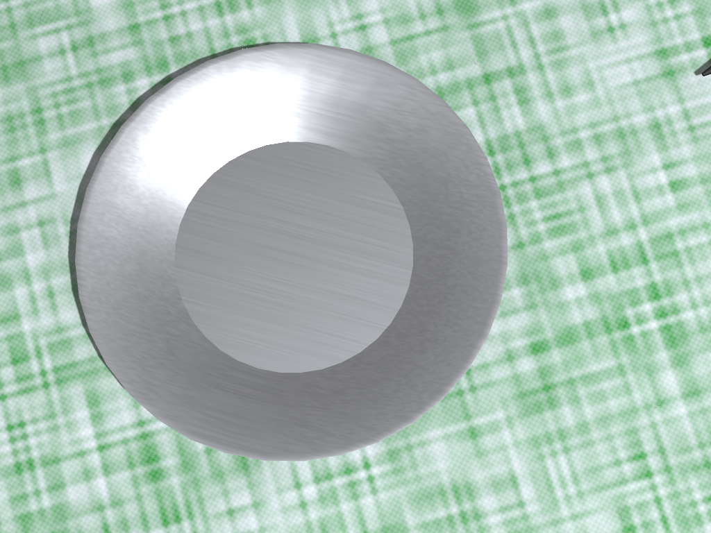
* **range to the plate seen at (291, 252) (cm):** 64.1
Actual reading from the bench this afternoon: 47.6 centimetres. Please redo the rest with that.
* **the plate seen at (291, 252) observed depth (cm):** 47.6
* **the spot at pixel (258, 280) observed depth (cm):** 47.4
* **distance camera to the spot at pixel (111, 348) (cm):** 45.9
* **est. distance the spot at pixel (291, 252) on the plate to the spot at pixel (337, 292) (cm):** 2
